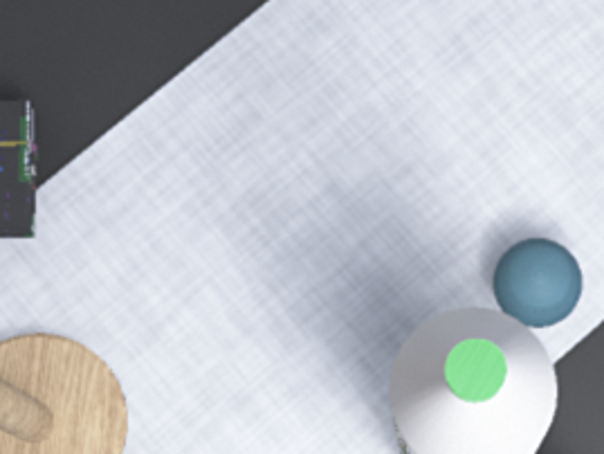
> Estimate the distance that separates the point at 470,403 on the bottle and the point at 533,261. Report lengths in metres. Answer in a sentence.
That's roughly 0.27 m.
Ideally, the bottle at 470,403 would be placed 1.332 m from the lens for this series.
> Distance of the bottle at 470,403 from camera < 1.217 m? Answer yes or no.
Yes.
